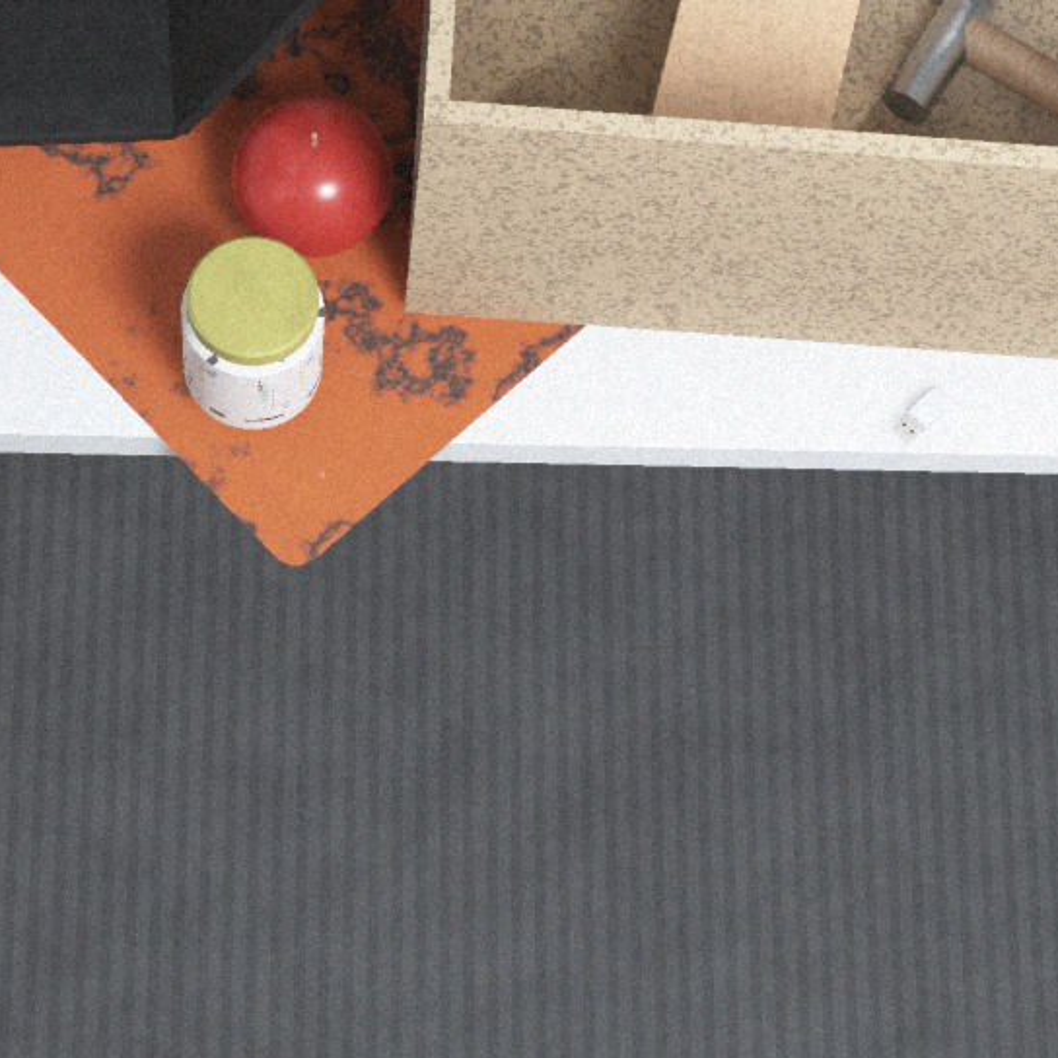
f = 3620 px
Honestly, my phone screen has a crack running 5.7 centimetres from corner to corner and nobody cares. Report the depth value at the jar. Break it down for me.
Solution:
Physical span ~ 6.7 cm
Endpoints: (183, 332), (321, 332)
Span in the image = 321 - 183 = 138 px
Depth = focal length * physical span / span in the image = 3620 * 6.7 / 138 = 175.8 cm
